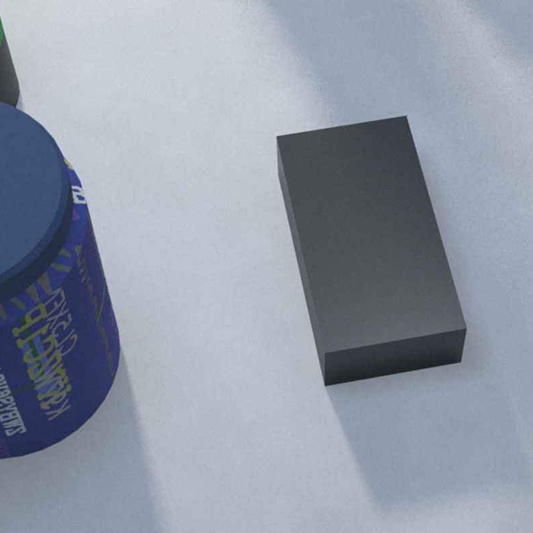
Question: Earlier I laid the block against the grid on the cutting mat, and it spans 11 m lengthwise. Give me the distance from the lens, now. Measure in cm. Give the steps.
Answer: 11 m can't be right, so I'll go by the picture.
Physical span ≈ 10.8 cm
Endpoints: (344, 125), (399, 373)
Apparent span = sqrt((399 - 344)^2 + (373 - 125)^2) = 254 px
Focal length ≈ 1450 px
Depth = focal length * physical span / apparent span = 1450 * 10.8 / 254 = 61.7 cm
